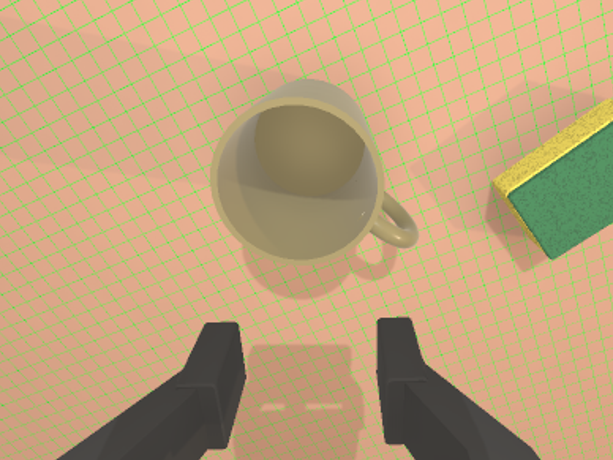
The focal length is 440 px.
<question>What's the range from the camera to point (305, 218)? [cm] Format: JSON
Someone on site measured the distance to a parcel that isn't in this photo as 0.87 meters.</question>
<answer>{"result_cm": 25.5}</answer>
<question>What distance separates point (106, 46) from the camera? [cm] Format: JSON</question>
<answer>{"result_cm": 27.2}</answer>
